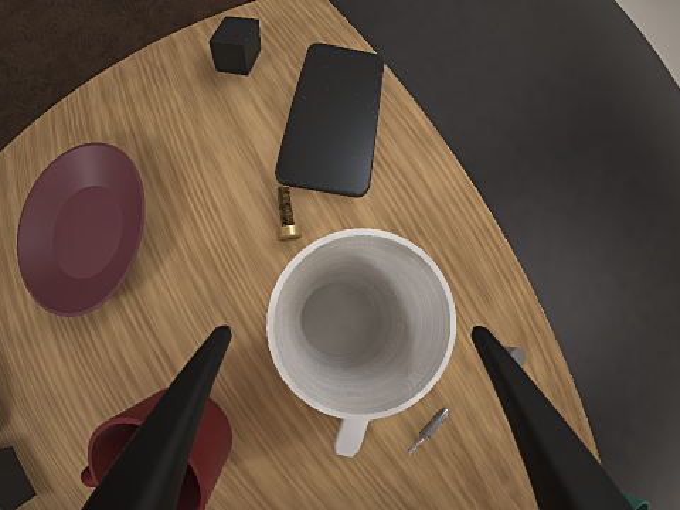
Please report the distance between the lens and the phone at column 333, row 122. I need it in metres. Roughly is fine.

0.26 metres

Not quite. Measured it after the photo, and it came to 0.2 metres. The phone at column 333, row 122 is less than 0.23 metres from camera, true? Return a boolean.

True

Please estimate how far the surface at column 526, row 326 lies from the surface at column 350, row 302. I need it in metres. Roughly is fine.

0.13 metres

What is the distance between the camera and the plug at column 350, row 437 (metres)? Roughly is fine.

0.17 metres

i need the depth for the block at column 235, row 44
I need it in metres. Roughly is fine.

0.17 metres

